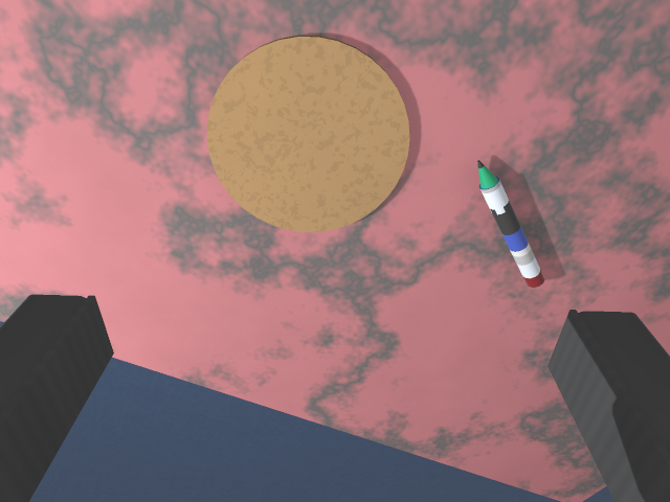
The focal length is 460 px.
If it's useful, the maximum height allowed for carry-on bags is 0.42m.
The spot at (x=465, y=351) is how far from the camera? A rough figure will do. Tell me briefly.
Depth: 0.32m.
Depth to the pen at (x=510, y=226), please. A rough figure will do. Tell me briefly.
Estimated at 0.25m.
